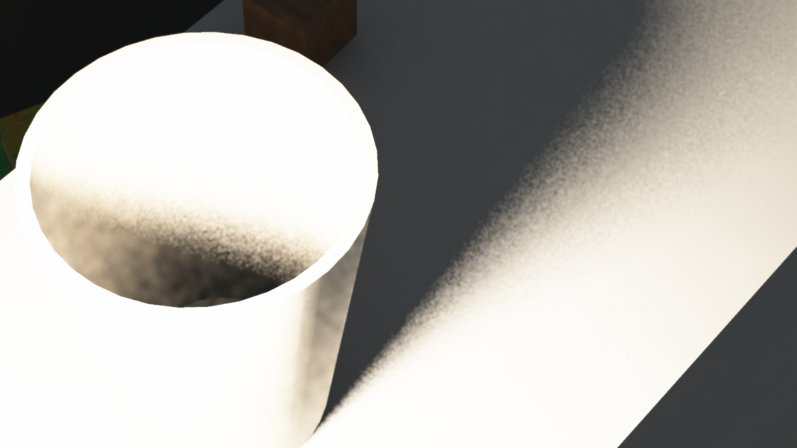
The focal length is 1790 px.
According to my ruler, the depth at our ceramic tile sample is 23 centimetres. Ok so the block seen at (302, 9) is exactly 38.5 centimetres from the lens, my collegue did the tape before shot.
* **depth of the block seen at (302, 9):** 38.5 centimetres.
